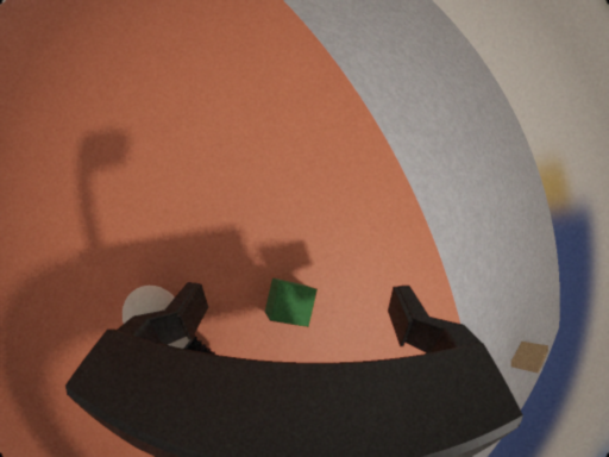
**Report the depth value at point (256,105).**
Roughly 187 mm from the viewpoint.

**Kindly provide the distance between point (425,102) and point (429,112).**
90 mm

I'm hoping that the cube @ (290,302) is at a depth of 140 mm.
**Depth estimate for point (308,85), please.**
Roughly 206 mm from the viewpoint.

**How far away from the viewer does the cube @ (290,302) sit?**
Somewhere near 149 mm.

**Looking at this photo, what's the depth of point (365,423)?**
Its depth is about 42 mm.

